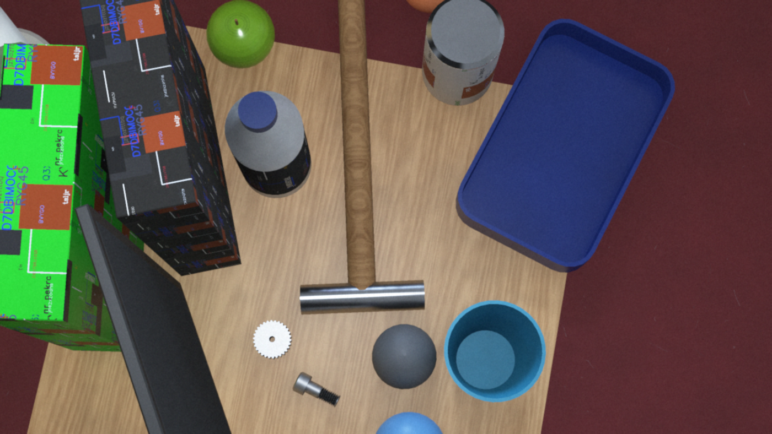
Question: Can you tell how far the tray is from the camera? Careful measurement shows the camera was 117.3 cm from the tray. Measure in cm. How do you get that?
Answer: Distance from the camera ≈ 117.3 cm (as stated)
So the depth is 117.3 cm.
